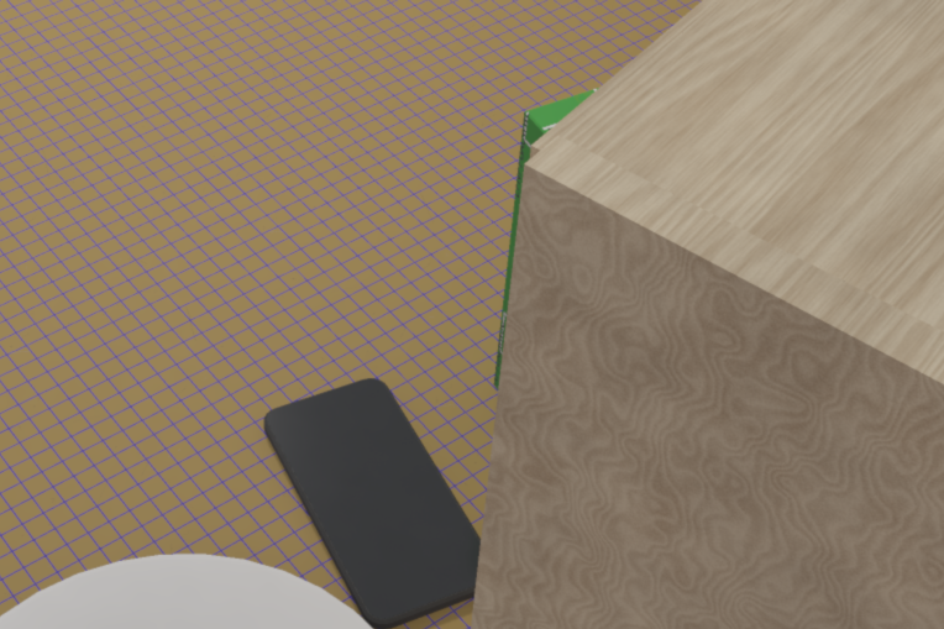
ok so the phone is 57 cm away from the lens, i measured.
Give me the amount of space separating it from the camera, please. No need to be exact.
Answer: 57 cm.
